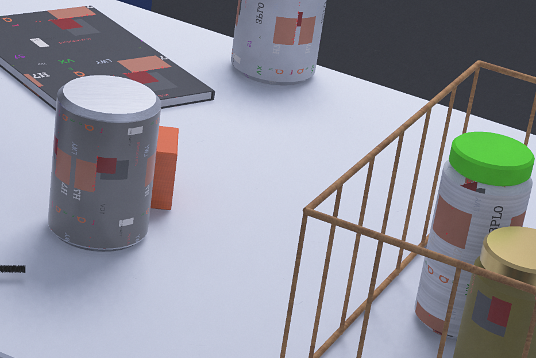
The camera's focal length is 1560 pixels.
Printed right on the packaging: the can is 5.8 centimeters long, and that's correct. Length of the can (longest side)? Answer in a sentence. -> The span of the can along its longest direction is 5.8 centimeters.
